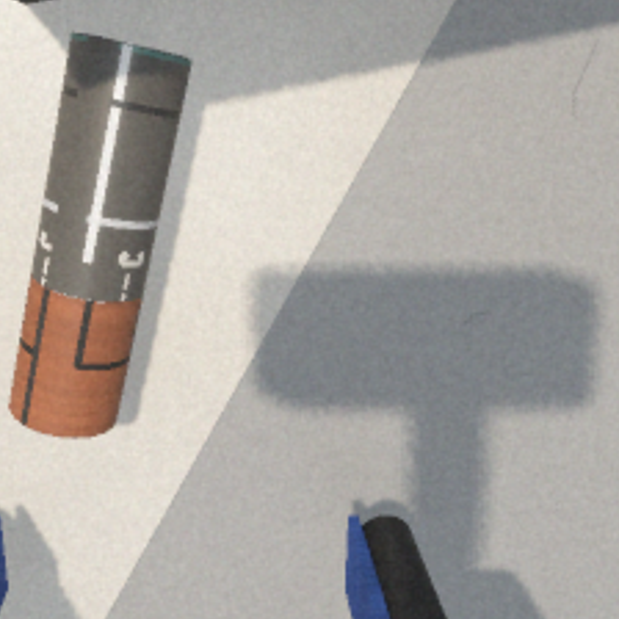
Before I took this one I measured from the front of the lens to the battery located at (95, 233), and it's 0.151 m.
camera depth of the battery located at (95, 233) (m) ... 0.151
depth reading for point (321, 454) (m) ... 0.21
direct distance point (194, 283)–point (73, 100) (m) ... 0.059
